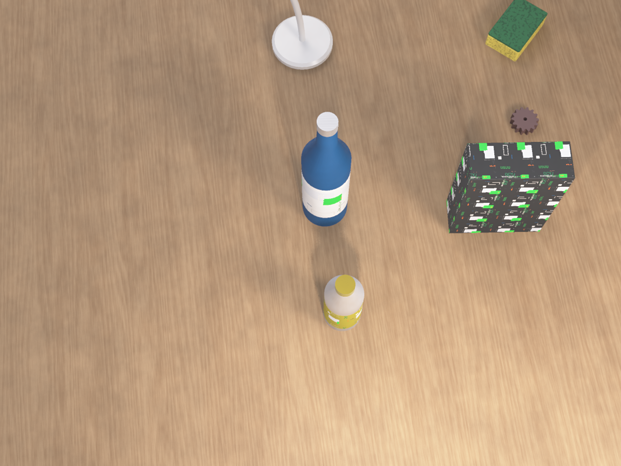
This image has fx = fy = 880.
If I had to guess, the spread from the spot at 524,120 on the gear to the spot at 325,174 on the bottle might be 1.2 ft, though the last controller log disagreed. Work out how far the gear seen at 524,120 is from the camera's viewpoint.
around 5 ft
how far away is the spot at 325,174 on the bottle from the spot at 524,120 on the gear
around 1.4 ft
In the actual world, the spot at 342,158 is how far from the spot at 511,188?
around 0.8 ft
